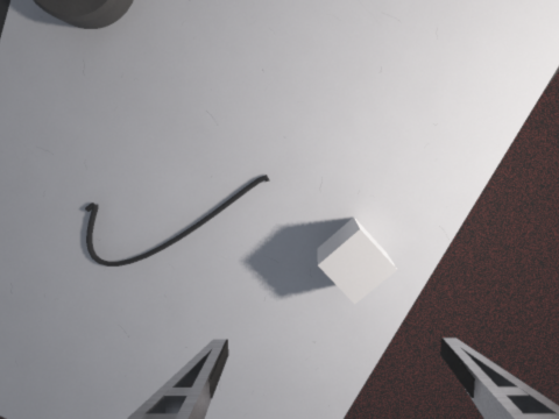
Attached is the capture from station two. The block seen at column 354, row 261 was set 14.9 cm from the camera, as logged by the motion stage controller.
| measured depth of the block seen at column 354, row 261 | 14.9 cm |
